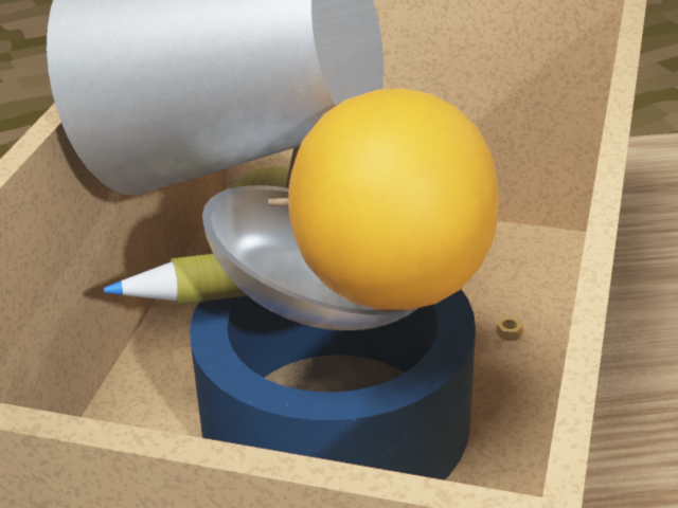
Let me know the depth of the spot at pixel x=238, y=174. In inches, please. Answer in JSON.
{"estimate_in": 23.1}
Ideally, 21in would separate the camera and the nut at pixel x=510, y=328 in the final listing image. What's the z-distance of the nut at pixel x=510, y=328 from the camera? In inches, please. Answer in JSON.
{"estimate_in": 19.5}
